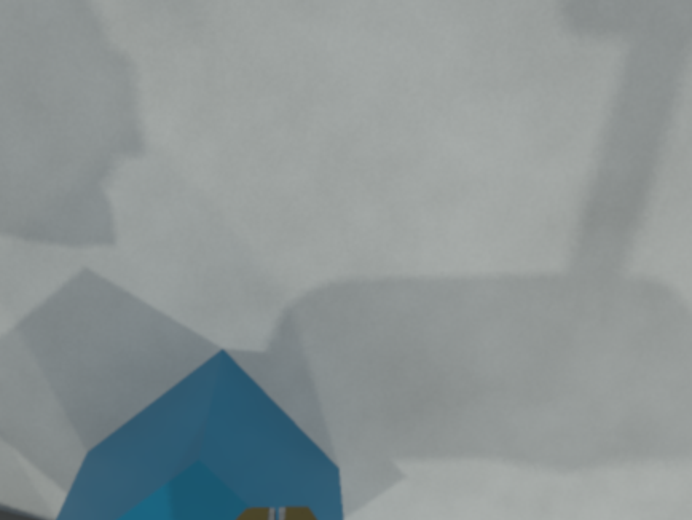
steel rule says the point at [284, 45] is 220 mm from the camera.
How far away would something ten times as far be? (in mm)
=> It works out to 2200 mm.
